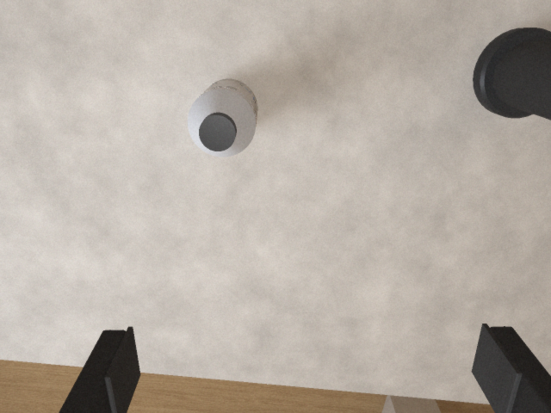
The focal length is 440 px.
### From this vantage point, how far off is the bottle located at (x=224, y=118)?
35 cm

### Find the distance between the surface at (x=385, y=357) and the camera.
60.5 cm

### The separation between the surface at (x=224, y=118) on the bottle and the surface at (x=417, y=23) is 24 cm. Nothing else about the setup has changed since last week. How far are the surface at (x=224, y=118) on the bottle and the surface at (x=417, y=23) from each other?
24 cm

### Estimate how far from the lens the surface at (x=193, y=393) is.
154.1 cm

